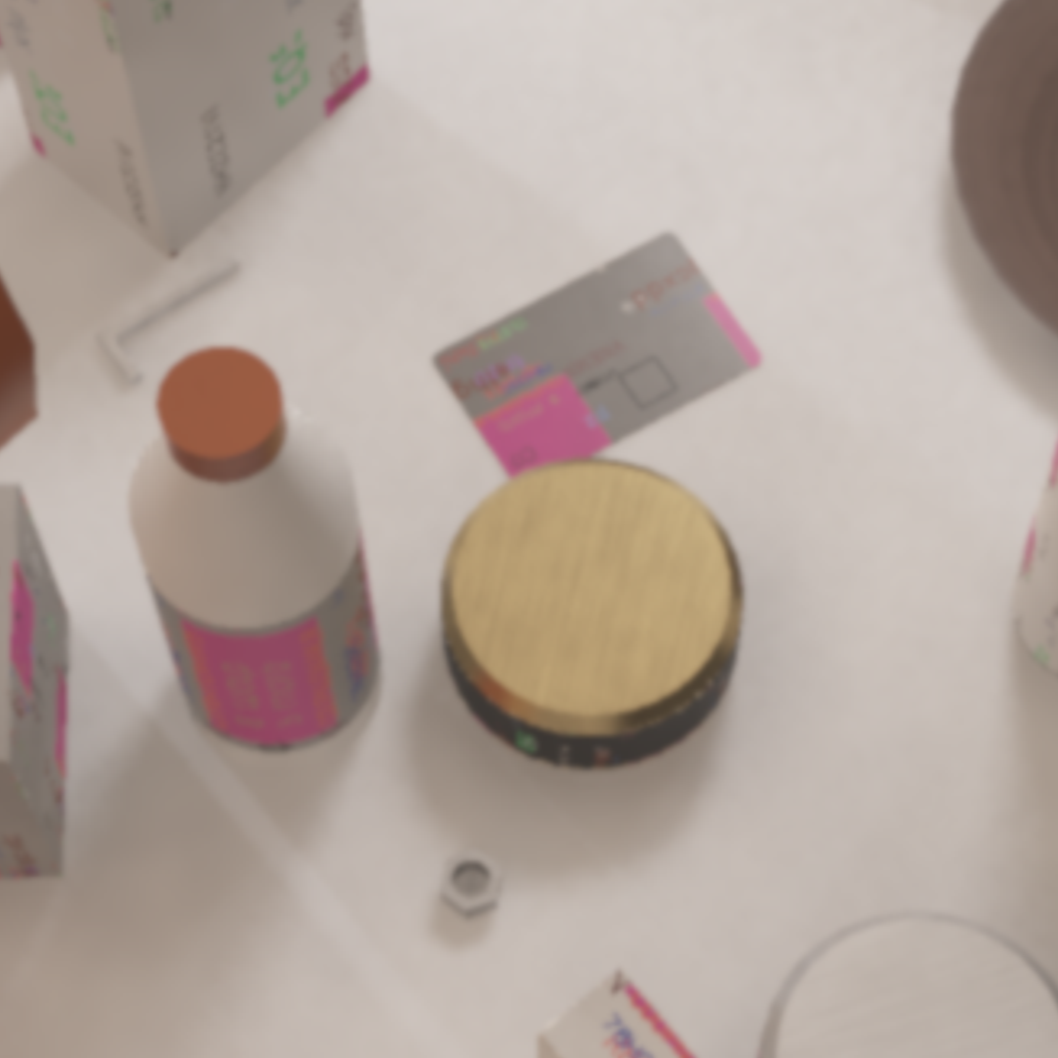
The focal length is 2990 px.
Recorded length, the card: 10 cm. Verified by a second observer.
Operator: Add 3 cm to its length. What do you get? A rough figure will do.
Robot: 13 cm.
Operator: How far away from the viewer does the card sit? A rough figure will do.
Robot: About 105 cm.
